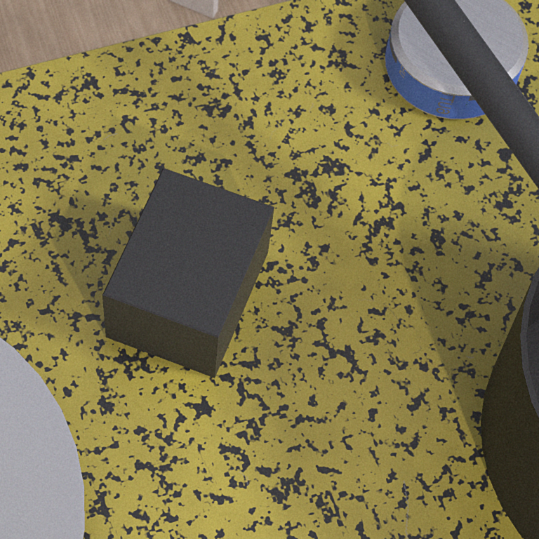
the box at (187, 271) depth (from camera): 79.1 centimeters
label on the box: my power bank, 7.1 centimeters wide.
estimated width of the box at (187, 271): 7.8 centimeters
